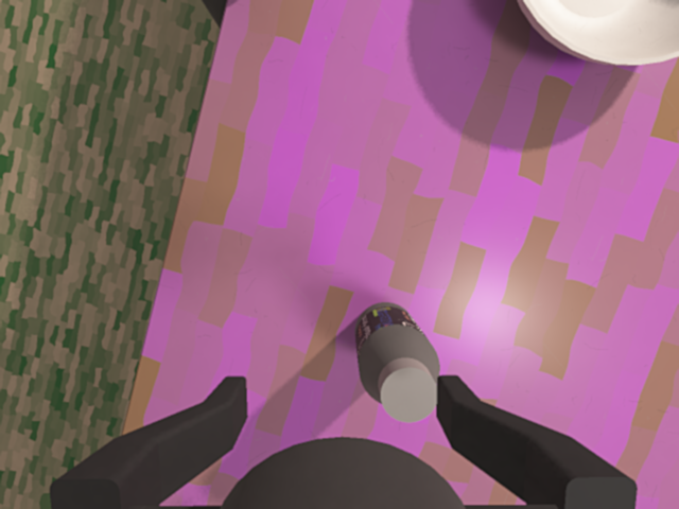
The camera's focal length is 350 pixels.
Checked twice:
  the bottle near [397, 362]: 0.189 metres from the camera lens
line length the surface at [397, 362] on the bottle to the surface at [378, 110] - 0.187 metres.
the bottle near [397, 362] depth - 0.189 metres.
